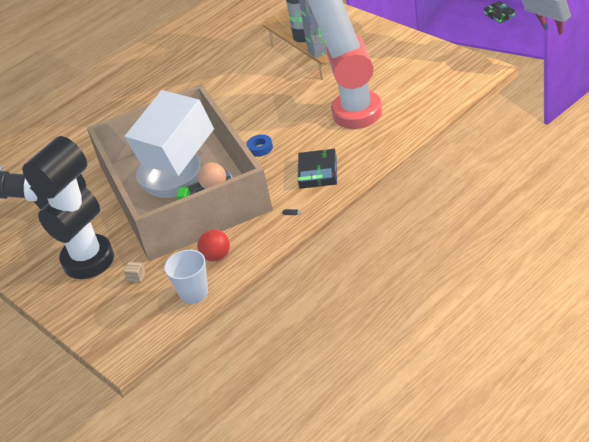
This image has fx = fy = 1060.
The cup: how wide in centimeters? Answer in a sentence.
Edge to edge, the cup spans 8 centimeters.
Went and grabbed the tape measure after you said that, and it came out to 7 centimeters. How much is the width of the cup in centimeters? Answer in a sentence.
Measured across, the cup comes to 7 centimeters.
